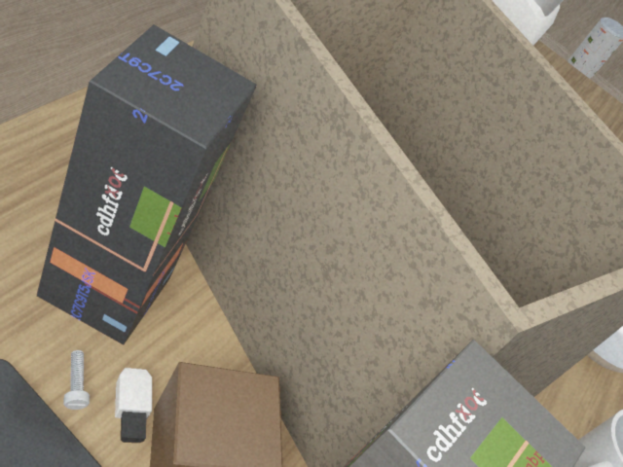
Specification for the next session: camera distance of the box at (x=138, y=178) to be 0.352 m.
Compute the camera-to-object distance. Around 0.419 m.
